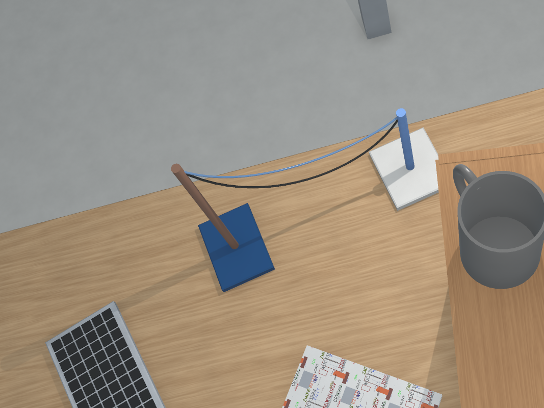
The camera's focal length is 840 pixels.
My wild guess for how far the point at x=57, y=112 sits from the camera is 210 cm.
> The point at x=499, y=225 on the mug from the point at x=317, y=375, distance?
approx. 50.4 cm
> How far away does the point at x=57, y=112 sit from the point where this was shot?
approx. 233.2 cm
